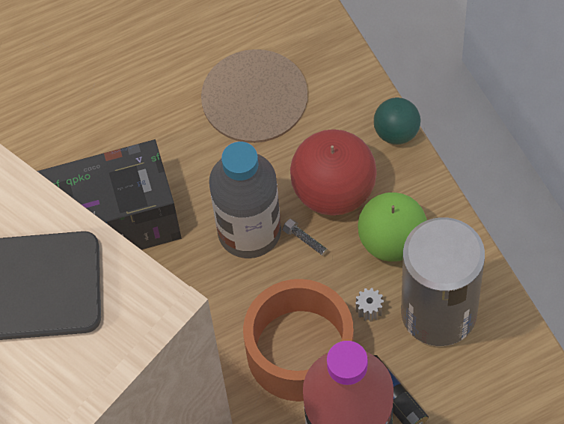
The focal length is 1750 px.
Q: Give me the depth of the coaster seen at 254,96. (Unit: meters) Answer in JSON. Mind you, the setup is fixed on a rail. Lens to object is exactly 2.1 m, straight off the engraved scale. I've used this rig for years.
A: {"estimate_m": 2.1}
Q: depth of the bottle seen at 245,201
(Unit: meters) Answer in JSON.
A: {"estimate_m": 1.9}
